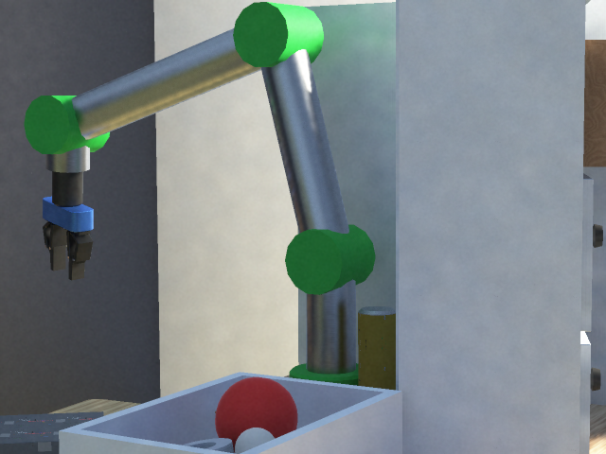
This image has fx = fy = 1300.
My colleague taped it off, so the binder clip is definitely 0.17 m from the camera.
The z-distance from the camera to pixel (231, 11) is 4.886 m.
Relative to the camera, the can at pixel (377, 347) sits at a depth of 1.771 m.
